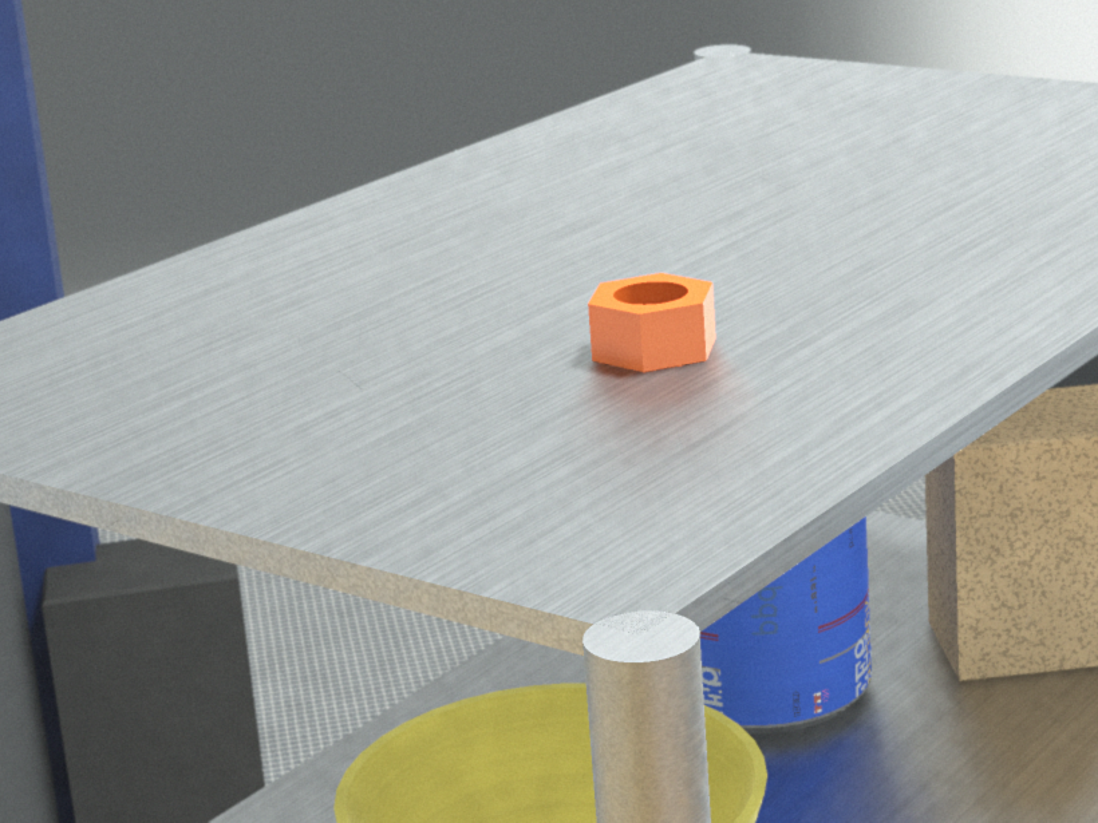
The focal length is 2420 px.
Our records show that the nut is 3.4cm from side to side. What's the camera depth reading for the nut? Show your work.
Physical span = 3.4 cm (given)
Edge pixels: (589, 327), (713, 318)
Span in the image = sqrt((713 - 589)^2 + (327 - 318)^2) = 124 px
Depth = focal length * physical span / span in the image = 2420 * 3.4 / 124 = 66.4 cm
